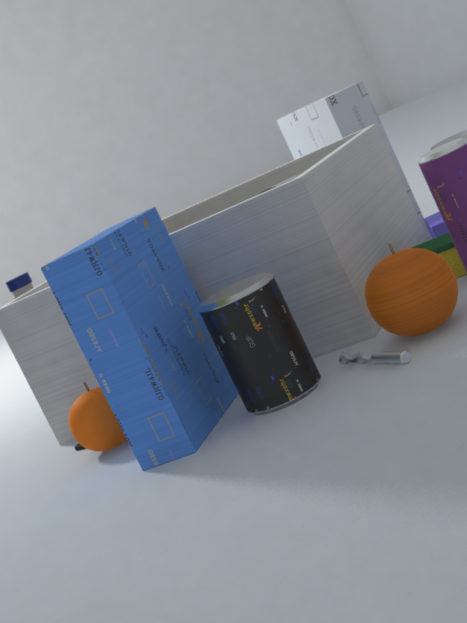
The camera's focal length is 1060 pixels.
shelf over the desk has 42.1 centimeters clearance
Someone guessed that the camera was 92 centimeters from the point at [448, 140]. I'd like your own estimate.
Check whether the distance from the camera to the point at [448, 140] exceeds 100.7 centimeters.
Yep
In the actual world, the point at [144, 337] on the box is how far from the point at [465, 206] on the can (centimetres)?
approx 34 centimeters
